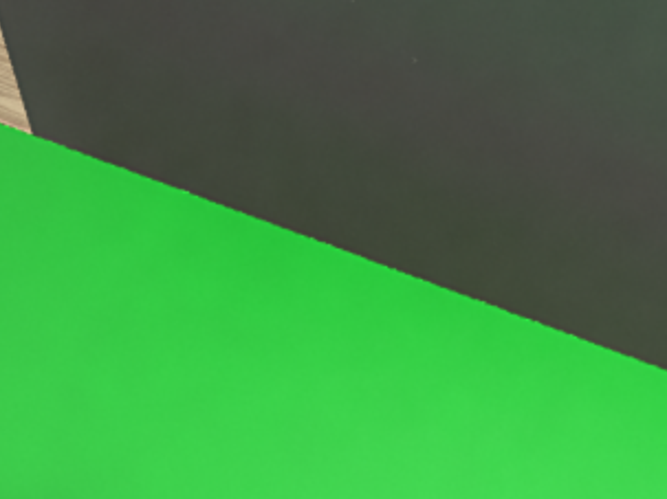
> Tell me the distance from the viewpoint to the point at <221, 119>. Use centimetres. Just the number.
58.3
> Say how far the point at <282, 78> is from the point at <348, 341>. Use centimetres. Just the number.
21.4
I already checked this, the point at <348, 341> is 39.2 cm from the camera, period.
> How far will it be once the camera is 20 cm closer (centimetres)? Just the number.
19.2
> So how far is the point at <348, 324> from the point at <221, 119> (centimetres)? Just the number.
24.9
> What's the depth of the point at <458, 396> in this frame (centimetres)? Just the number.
38.6
